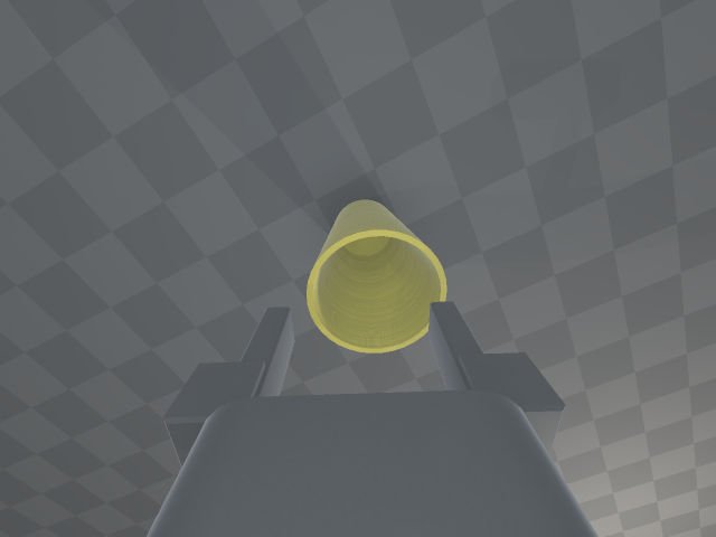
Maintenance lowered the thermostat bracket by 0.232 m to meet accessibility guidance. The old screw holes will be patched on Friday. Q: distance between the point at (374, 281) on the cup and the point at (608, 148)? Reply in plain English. The segment joining the point at (374, 281) on the cup and the point at (608, 148) has a length of 0.2 m.
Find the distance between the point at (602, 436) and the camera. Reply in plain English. Seen from the camera, the point at (602, 436) lies at a depth of 0.37 m.
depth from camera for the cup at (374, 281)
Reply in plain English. The distance from the camera to the cup at (374, 281) is 0.226 m.
